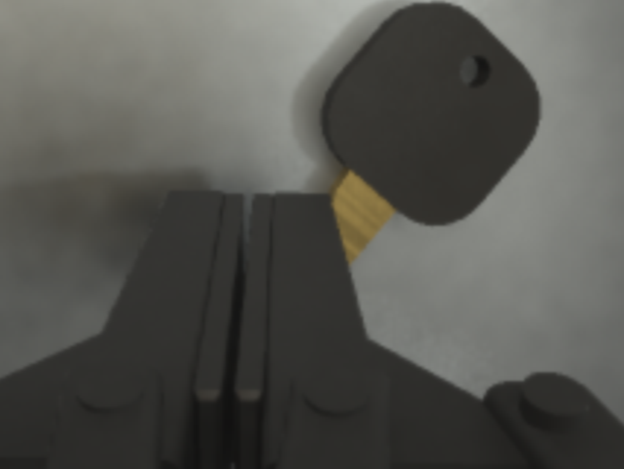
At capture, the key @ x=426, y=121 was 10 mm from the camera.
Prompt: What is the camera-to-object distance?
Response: 10 mm can't be right. It looks like about 10.3cm.

